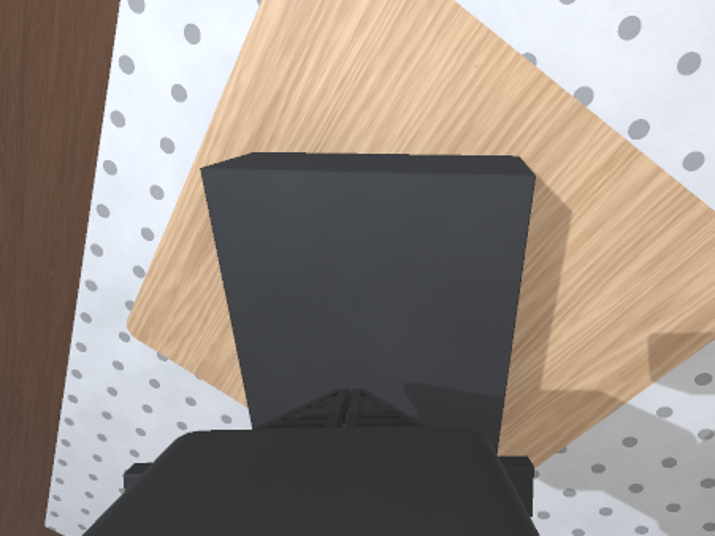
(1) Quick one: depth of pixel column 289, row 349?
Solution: 22.5 cm.
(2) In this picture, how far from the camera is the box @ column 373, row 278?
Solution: 19.5 cm.
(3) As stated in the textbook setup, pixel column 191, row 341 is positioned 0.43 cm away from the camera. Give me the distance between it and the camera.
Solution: About 31.7 cm, going by the photo. Is 0.43 cm a typo?
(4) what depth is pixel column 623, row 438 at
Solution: 26.3 cm.
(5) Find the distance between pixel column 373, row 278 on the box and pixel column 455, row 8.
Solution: 13.5 cm.
